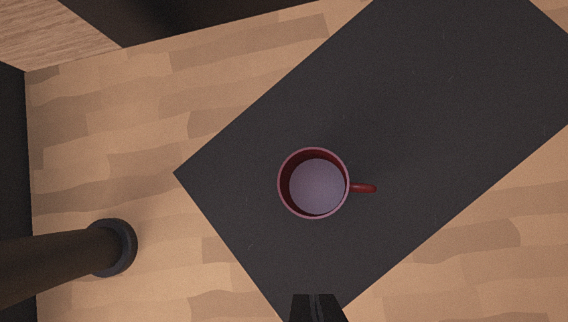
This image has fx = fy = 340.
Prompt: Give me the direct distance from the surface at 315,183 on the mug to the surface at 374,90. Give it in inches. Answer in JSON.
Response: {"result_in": 6.5}

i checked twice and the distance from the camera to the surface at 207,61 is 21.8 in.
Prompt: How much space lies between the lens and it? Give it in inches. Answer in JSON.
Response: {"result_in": 21.8}

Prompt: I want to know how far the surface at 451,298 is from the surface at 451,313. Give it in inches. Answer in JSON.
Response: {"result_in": 0.8}

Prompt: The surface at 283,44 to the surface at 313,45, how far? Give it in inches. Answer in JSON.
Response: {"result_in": 1.9}

